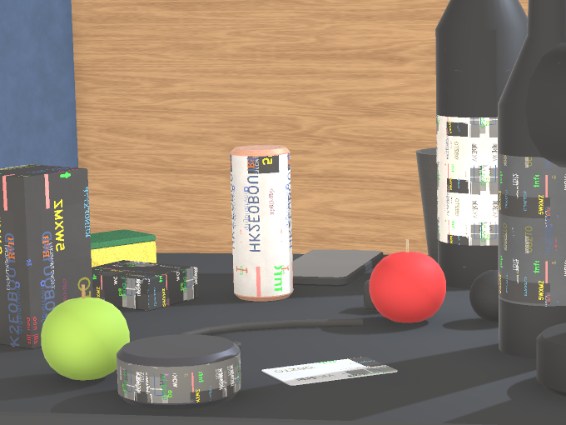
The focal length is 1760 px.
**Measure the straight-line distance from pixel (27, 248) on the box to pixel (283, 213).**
about 0.9 ft

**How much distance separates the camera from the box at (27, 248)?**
about 4.5 ft

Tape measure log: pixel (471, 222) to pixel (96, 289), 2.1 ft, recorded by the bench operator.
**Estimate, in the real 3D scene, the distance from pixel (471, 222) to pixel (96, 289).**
2.1 ft

